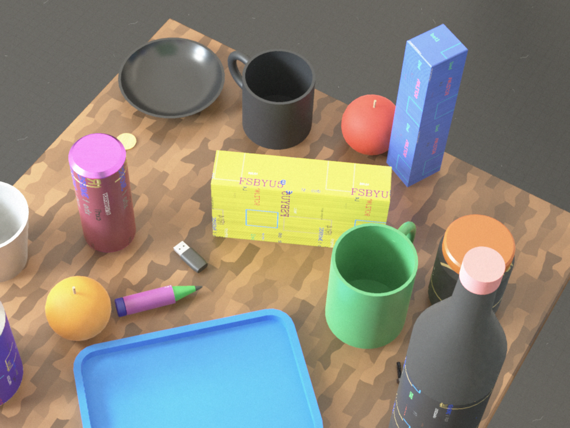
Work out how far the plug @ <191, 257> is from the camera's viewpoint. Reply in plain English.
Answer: The depth at the plug @ <191, 257> is 117.6 cm.
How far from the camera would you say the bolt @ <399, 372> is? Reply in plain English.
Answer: Seen from the camera, the bolt @ <399, 372> lies at a depth of 111.4 cm.
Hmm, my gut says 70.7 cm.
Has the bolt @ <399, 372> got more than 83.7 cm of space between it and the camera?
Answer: yep
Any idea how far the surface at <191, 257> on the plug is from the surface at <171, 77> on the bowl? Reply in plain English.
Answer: In the real scene, the surface at <191, 257> on the plug and the surface at <171, 77> on the bowl are separated by 24.2 cm, point to point.
